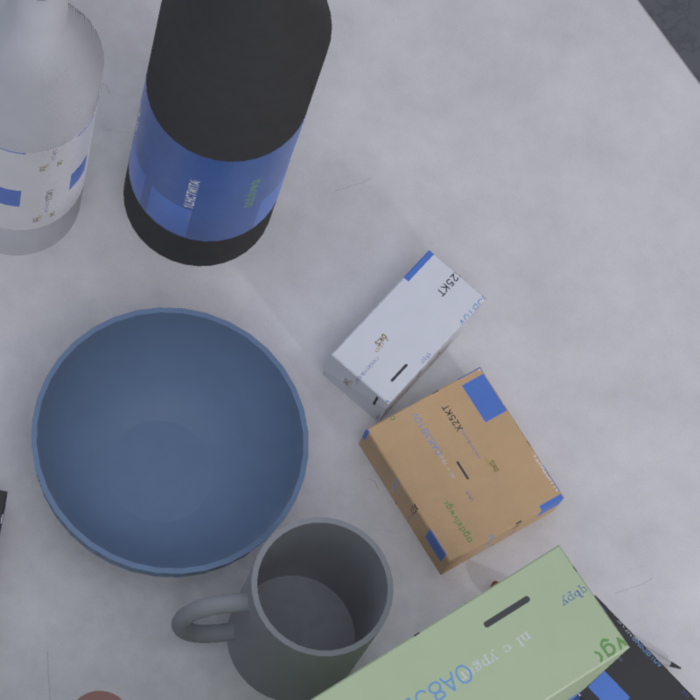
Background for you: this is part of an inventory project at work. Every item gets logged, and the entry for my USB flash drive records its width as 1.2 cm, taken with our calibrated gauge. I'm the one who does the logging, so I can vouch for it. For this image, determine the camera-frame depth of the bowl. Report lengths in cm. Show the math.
Real size ≈ 15.1 cm
Opposite edges: (31, 442), (308, 442)
Size in pixels = 308 − 31 = 277 px
Focal length ≈ 2810 px
Depth = focal length × real size ÷ size in pixels = 2810 × 15.1 ÷ 277 = 153.2 cm
